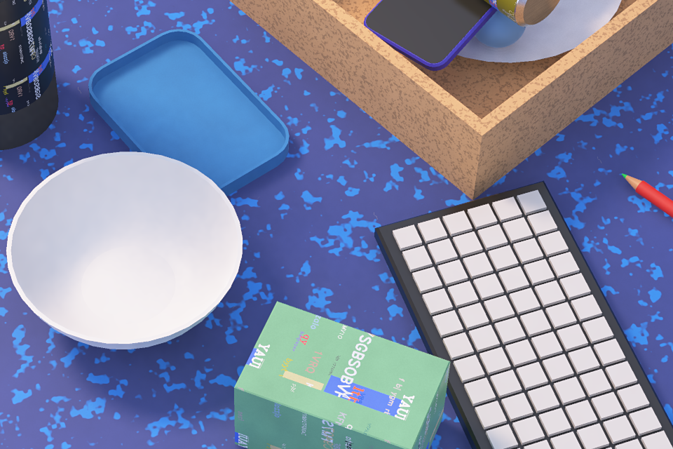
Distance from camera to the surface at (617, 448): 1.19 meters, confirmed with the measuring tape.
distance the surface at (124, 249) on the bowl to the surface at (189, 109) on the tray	0.12 meters
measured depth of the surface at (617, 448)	1.19 meters
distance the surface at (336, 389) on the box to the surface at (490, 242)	0.17 meters
